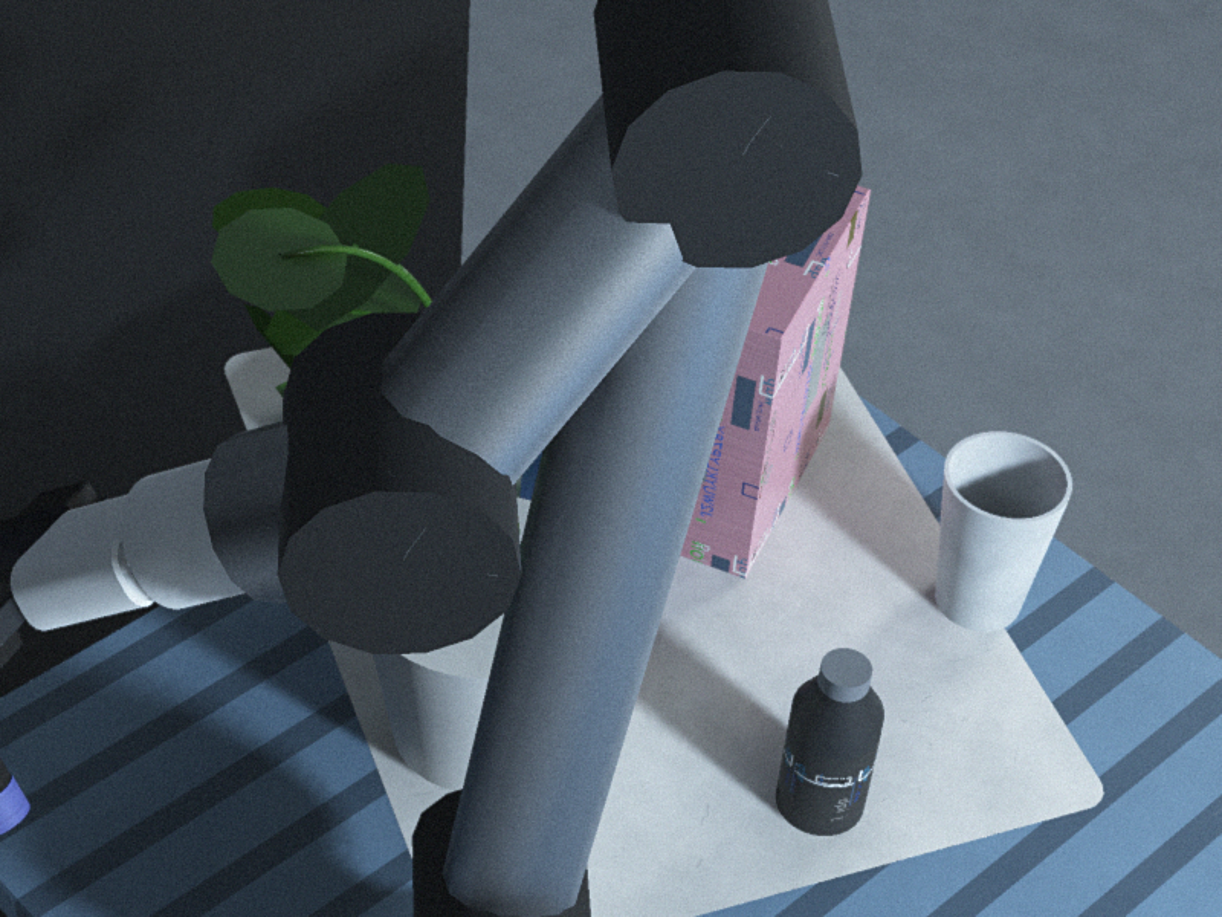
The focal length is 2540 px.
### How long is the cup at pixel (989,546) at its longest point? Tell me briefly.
Roughly 0.13 m.

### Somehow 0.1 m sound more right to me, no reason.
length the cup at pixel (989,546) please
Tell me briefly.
My estimate is 0.13 m.

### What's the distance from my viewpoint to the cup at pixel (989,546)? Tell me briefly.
About 1.59 m.

